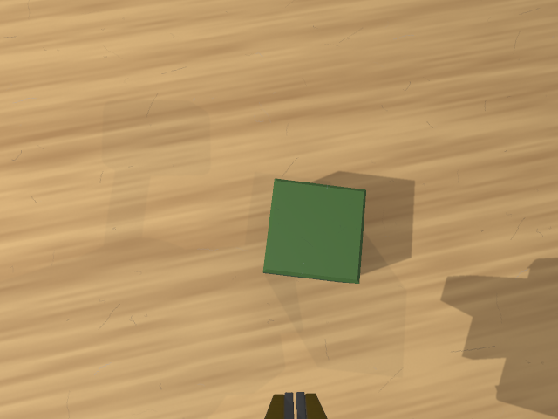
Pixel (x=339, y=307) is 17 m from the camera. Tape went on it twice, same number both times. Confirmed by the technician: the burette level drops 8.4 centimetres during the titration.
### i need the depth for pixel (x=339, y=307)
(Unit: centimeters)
Roughly 16.7 centimetres. The 17 m figure must have the wrong number or unit.

